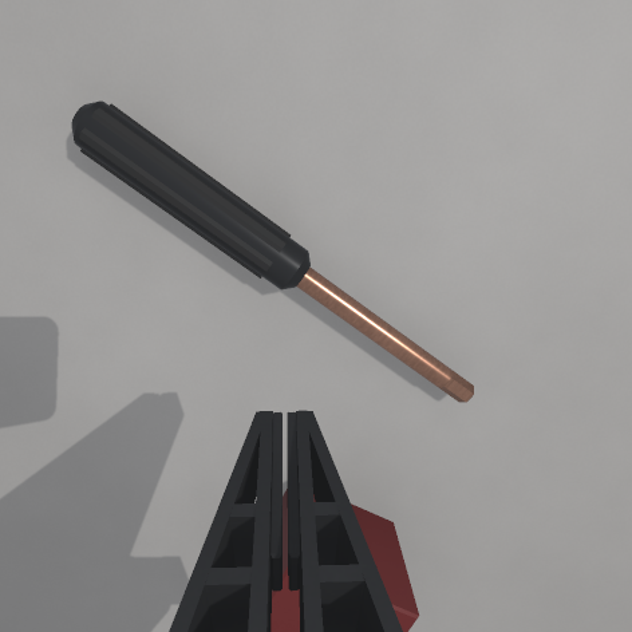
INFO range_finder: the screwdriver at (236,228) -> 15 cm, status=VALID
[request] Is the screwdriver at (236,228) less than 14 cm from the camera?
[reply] No
